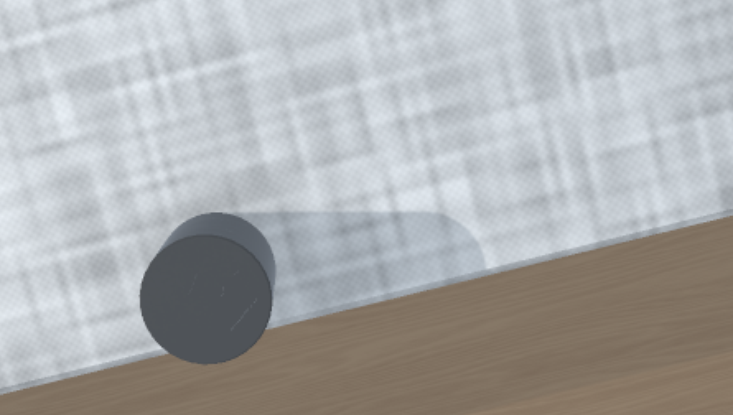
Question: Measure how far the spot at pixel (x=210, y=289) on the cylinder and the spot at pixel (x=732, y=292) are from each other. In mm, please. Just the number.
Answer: 901

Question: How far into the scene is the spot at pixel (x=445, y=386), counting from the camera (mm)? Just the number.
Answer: 1030

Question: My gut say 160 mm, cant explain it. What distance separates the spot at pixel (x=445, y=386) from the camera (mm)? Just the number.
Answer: 1030

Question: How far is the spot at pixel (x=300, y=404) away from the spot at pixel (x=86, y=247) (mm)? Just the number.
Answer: 803

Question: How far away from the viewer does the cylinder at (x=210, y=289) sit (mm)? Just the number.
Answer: 214

